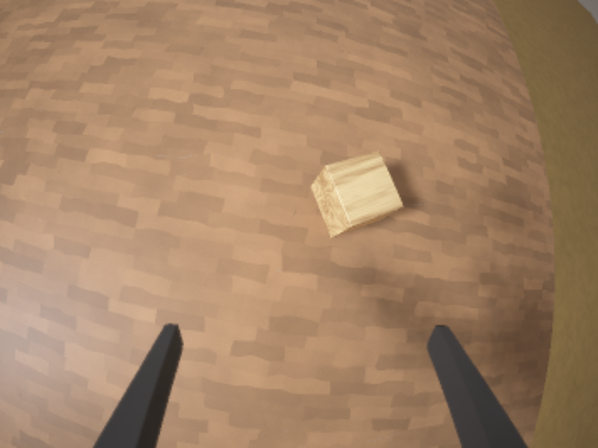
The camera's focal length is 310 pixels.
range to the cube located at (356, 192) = 18.3 cm
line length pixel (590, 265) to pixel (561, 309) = 42.4 cm
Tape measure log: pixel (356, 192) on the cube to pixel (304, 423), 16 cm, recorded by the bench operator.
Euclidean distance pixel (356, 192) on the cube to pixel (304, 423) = 16 cm
